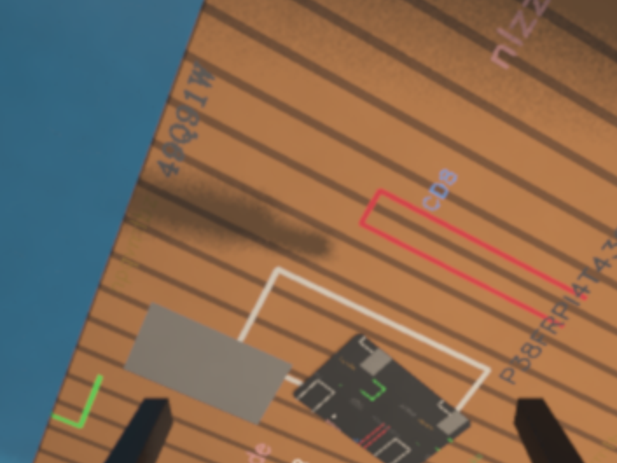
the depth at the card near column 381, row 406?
Roughly 25.4 cm.
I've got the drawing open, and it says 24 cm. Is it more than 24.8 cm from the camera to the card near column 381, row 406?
No.
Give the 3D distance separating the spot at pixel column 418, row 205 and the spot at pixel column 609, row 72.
Roughly 8.7 cm.
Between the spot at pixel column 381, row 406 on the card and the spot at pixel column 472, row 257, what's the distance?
Roughly 9 cm.
